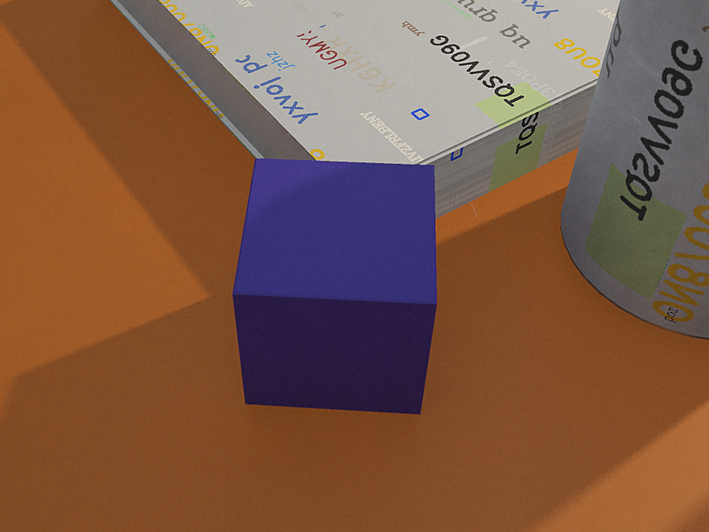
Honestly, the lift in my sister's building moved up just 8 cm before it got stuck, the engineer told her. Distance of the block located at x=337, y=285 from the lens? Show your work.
Physical span ≈ 4.4 cm
Edges: (234, 282), (436, 290)
Span in pixels = √((436 − 234)² + (290 − 282)²) = 202 px
Focal length ≈ 910 px
Distance = focal length × physical span / span in pixels = 910 × 4.4 / 202 = 19.8 cm
